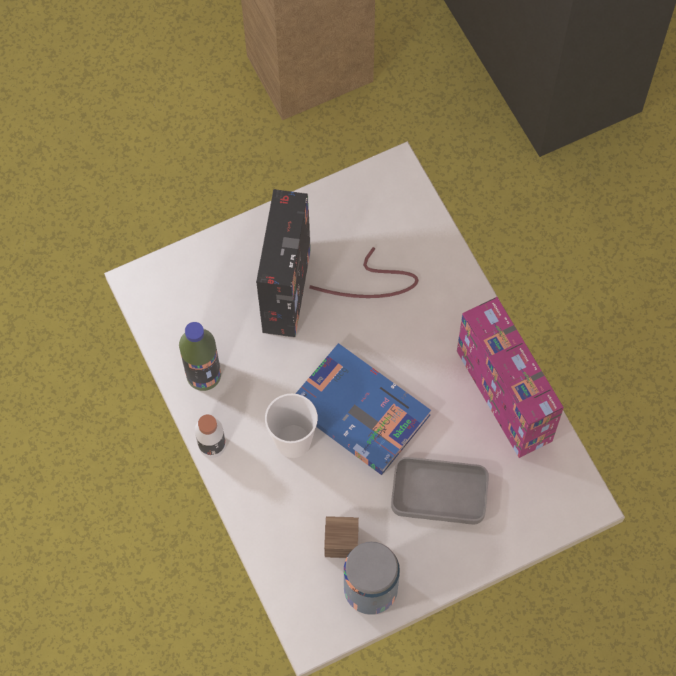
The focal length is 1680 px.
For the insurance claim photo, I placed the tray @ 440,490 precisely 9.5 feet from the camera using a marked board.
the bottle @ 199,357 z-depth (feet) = 9.3
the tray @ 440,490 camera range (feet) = 9.5
